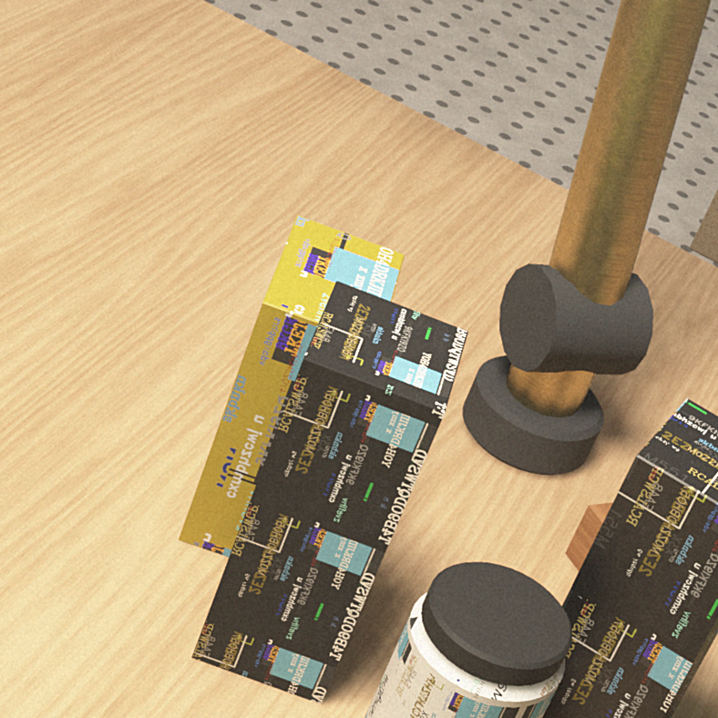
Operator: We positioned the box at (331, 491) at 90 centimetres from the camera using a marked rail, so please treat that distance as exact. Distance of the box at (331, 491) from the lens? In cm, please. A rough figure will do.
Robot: 90
